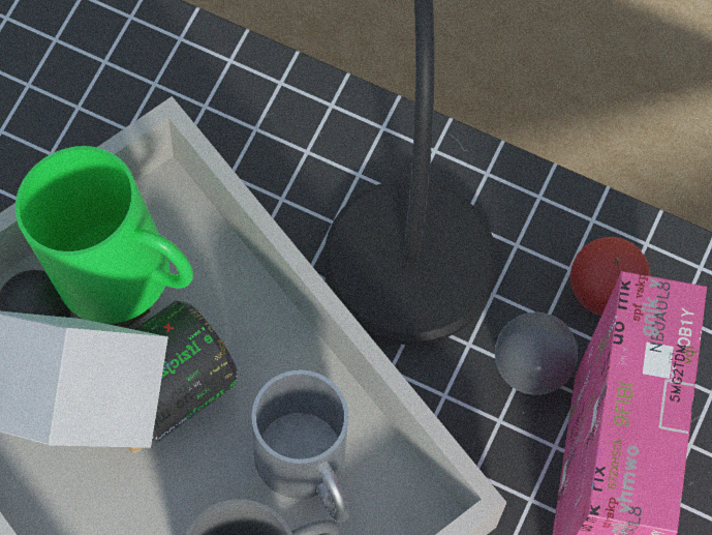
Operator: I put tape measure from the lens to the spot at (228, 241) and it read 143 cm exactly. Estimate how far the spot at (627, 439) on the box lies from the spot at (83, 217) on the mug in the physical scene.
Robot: The vector from the spot at (83, 217) on the mug to the spot at (627, 439) on the box has a length of 42 cm.
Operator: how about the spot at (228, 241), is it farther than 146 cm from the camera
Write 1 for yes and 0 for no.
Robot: 0
